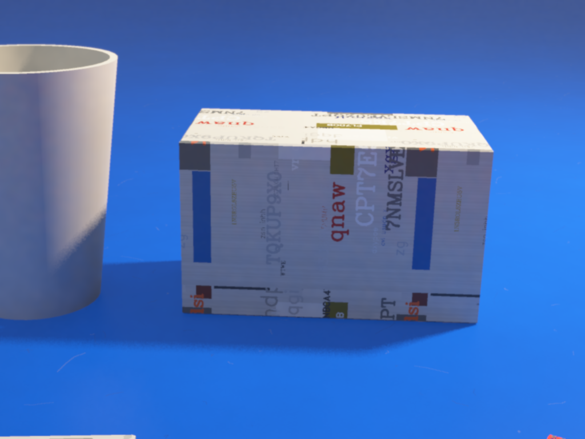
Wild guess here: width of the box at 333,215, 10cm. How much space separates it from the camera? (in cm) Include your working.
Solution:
True span ≈ 12.6 cm
Opposite edges: (180, 209), (486, 220)
Span in pixels = √((486 − 180)² + (220 − 209)²) = 306 px
Focal length ≈ 900 px
Depth = focal length × true span / span in pixels = 900 × 12.6 / 306 = 37.1 cm
